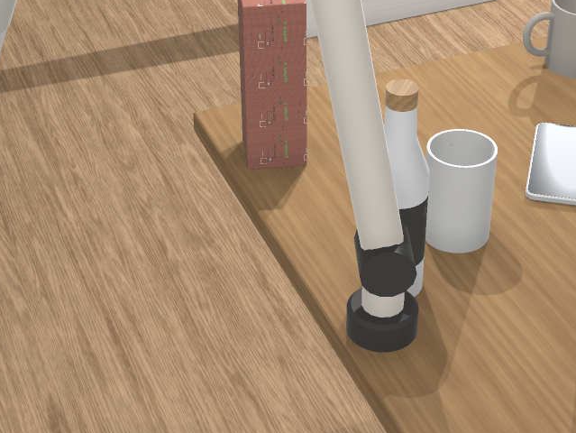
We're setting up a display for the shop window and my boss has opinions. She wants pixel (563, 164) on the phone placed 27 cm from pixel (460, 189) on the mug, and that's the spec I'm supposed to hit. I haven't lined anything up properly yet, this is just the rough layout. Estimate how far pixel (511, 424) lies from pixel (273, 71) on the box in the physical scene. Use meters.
0.481 metres
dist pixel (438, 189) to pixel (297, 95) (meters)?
0.212 metres
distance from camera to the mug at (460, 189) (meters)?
1.314 metres
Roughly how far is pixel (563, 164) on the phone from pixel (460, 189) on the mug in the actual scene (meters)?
0.218 metres
